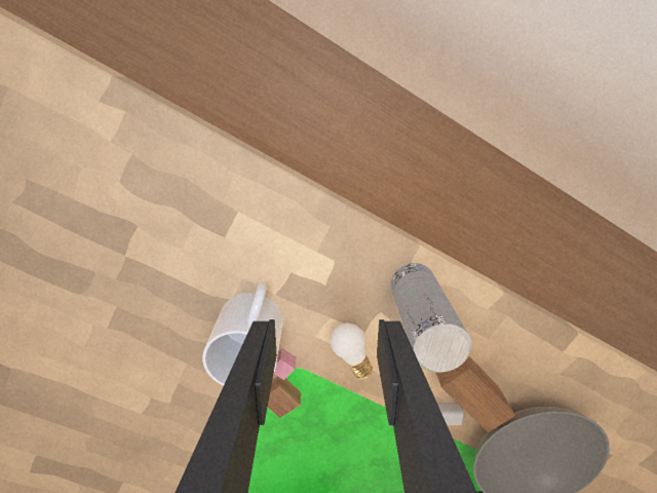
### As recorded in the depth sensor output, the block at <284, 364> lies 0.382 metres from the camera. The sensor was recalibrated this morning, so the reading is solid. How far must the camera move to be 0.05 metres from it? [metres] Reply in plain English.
It works out to 0.332 metres.

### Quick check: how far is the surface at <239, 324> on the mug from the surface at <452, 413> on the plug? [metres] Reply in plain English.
The vector from the surface at <239, 324> on the mug to the surface at <452, 413> on the plug has a length of 0.251 metres.

